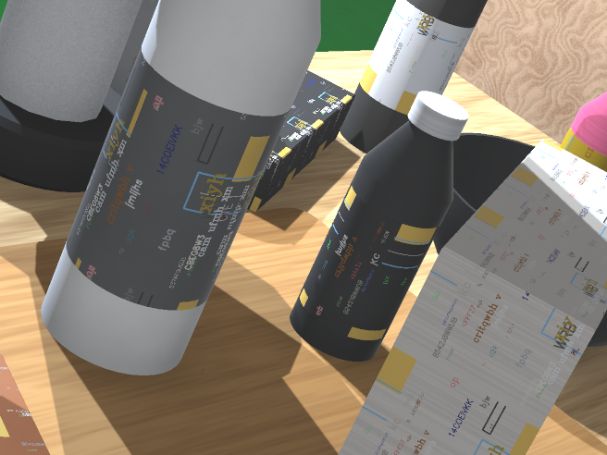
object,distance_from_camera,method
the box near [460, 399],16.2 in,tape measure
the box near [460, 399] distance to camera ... 16.2 in
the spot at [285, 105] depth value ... 21.1 in
